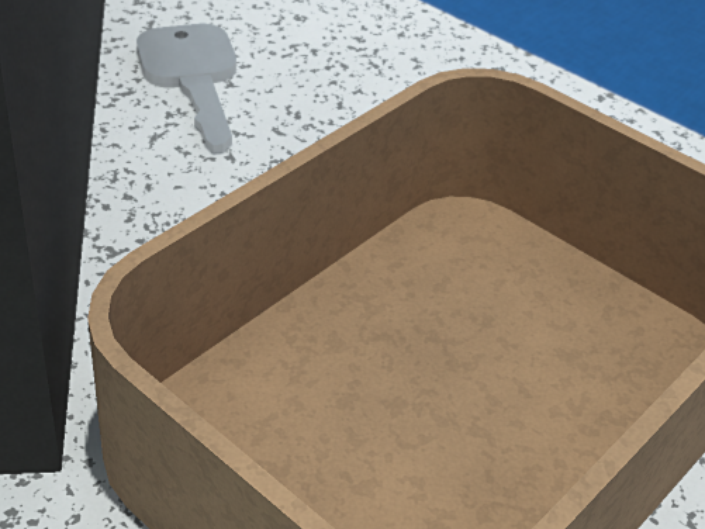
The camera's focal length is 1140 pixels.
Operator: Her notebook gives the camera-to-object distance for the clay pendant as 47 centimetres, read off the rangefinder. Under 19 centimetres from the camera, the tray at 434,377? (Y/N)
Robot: N
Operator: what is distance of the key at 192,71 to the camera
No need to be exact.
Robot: Approximately 31 centimetres.
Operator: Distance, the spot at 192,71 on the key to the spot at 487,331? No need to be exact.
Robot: 12 centimetres
